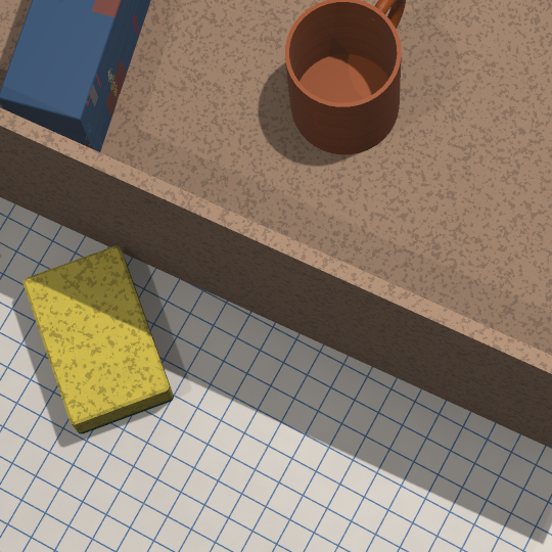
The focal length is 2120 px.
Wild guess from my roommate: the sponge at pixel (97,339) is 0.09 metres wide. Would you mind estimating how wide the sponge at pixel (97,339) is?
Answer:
The sponge at pixel (97,339) measures 0.07 metres across.
